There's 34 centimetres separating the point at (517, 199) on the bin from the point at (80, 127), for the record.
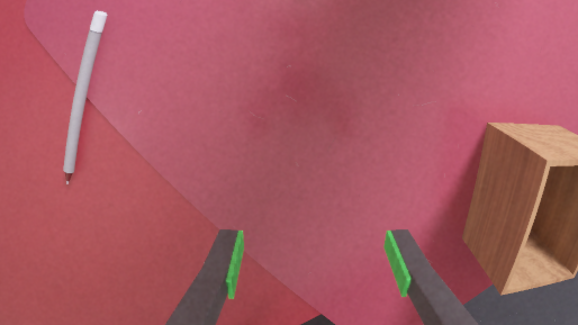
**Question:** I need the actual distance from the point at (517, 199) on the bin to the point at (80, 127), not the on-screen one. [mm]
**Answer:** 340

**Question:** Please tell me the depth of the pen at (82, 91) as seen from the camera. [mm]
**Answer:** 229

